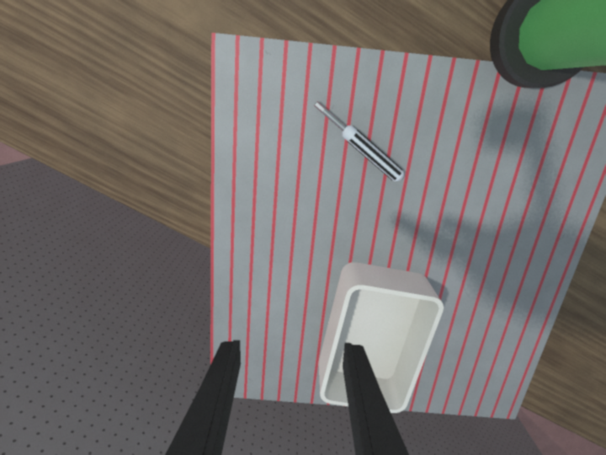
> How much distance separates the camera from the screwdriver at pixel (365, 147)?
Along the camera's viewing axis, the screwdriver at pixel (365, 147) is 35.3 centimetres out.
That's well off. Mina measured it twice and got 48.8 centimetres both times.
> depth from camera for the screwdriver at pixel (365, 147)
The screwdriver at pixel (365, 147) has a depth from the camera of 48.8 centimetres.
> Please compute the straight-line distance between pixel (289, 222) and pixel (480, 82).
The vector from pixel (289, 222) to pixel (480, 82) has a length of 32.1 centimetres.
